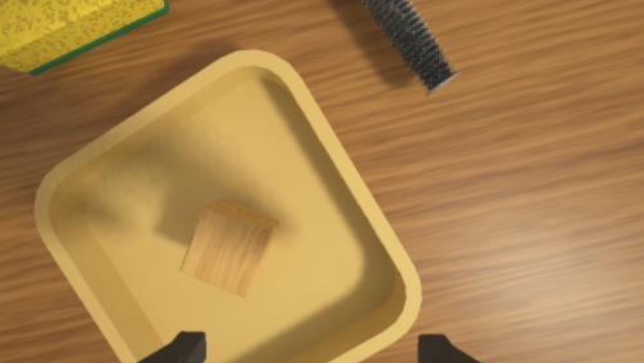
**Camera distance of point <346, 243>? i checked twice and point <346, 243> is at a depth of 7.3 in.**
7.3 in.

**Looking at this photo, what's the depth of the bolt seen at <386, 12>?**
6.1 in.

